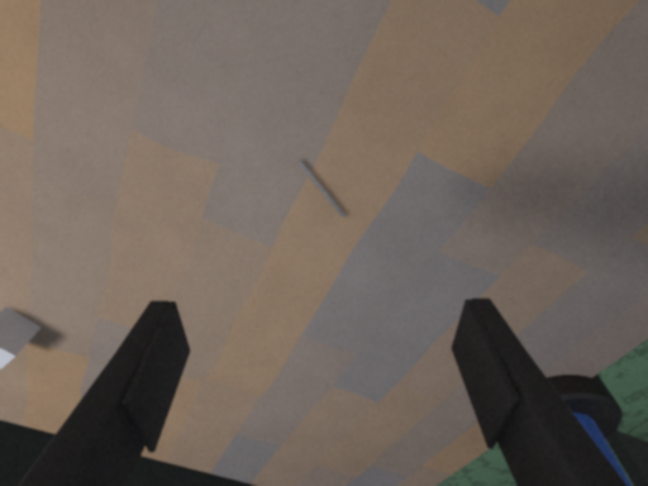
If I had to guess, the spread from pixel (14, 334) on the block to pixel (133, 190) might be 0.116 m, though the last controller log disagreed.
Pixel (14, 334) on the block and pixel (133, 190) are 0.166 m apart.
